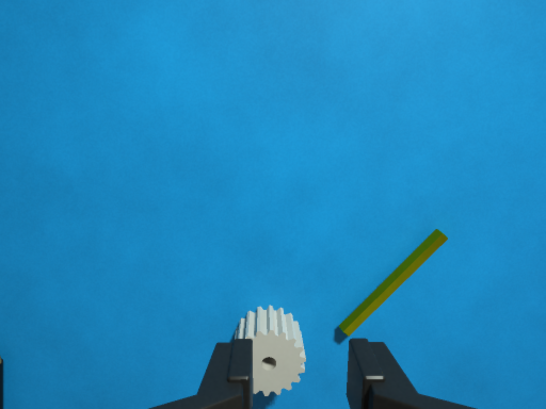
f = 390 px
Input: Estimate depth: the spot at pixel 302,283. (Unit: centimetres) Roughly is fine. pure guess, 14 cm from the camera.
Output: ~18 cm
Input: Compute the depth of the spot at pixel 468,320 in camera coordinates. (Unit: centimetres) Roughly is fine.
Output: ~19 cm
